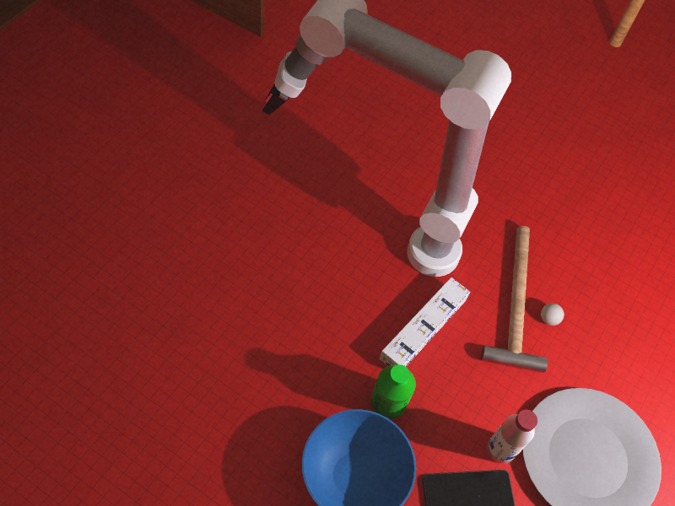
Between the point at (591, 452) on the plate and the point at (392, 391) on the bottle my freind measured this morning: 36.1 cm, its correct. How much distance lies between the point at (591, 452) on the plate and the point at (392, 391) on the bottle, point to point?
36.1 cm
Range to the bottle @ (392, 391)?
123.7 cm
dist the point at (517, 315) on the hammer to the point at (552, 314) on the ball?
6 cm
